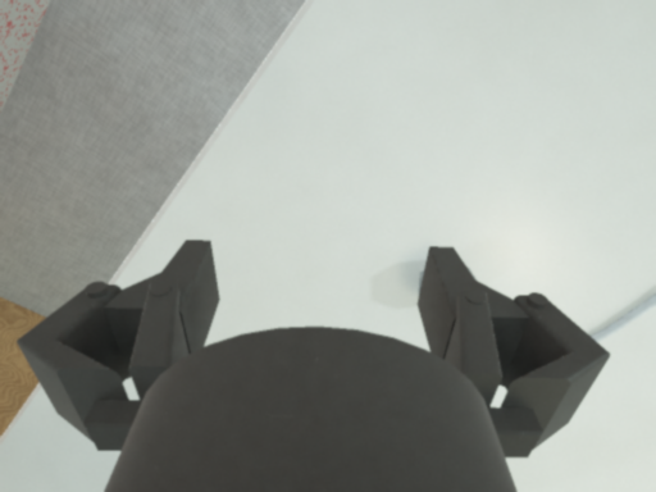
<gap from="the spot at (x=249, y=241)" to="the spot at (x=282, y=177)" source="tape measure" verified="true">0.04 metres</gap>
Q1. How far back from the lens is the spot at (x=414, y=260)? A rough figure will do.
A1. 0.22 metres

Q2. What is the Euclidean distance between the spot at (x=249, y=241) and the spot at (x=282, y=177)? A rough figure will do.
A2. 0.04 metres

